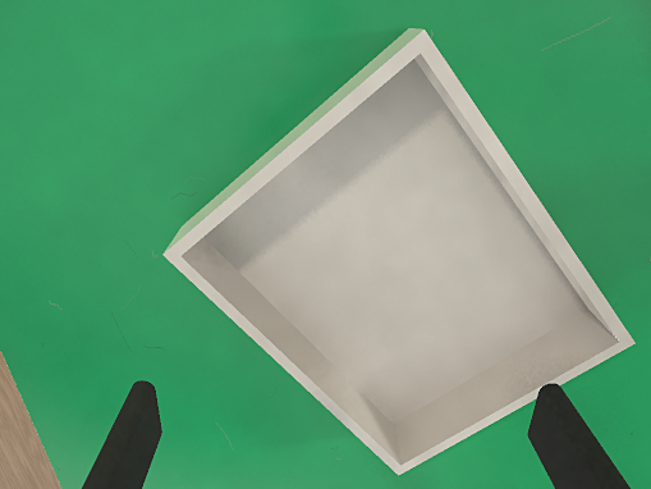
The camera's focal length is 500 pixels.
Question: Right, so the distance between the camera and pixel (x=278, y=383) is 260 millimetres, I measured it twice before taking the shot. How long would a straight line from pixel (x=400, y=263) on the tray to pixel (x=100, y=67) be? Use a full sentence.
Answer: The distance from pixel (x=400, y=263) on the tray to pixel (x=100, y=67) is 148 millimetres.

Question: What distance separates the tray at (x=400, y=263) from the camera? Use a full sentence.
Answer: The distance from the camera to the tray at (x=400, y=263) is 229 millimetres.

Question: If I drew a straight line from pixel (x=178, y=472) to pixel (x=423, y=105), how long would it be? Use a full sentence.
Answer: The distance from pixel (x=178, y=472) to pixel (x=423, y=105) is 241 millimetres.

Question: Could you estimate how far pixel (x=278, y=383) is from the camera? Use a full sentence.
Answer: Pixel (x=278, y=383) has a depth from the camera of 260 millimetres.

